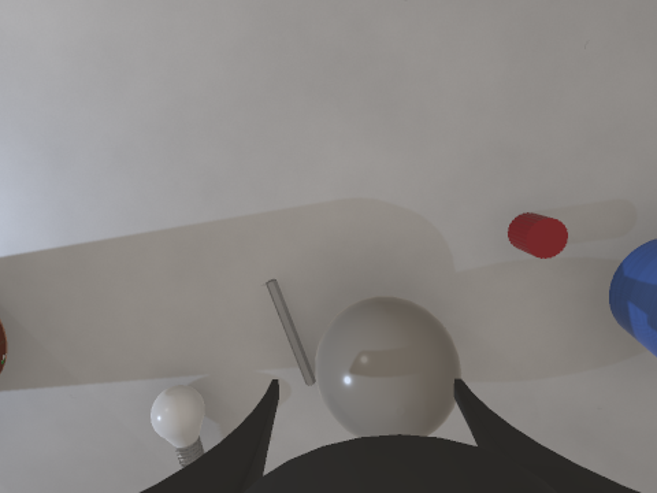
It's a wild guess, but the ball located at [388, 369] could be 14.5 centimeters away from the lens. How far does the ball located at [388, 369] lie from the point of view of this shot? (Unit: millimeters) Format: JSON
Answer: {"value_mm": 158}
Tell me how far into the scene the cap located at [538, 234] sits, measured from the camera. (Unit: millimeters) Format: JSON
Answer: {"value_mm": 193}
